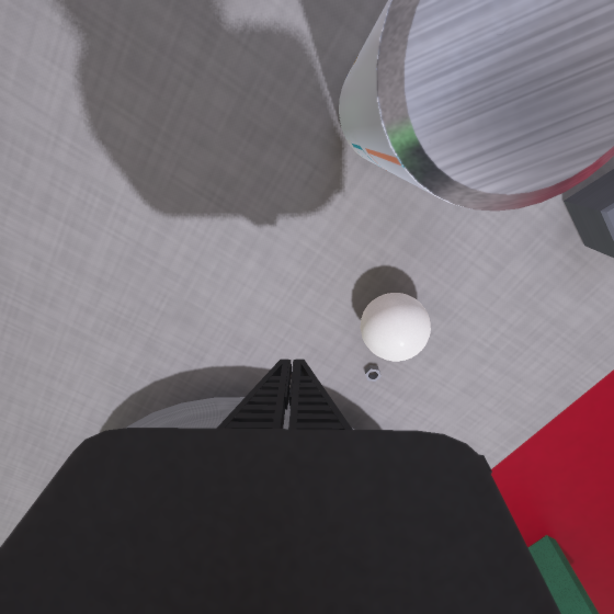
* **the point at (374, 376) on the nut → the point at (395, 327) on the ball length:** 2.6 inches
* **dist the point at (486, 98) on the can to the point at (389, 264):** 6.1 inches
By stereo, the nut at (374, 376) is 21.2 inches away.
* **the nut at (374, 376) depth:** 21.2 inches
